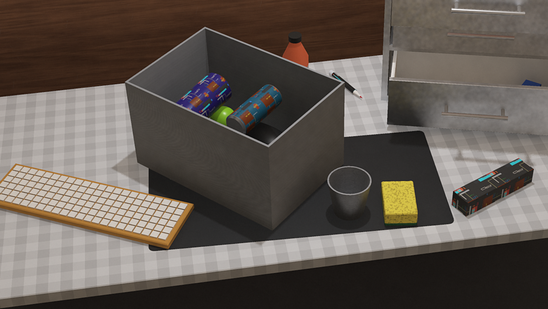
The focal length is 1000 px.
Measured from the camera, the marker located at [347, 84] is 2.4 m away.
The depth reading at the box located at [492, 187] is 2.1 m.
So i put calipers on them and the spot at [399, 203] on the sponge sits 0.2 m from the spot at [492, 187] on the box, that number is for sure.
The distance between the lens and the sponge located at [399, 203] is 2 m.
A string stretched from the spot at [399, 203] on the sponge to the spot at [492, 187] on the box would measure 0.2 m.
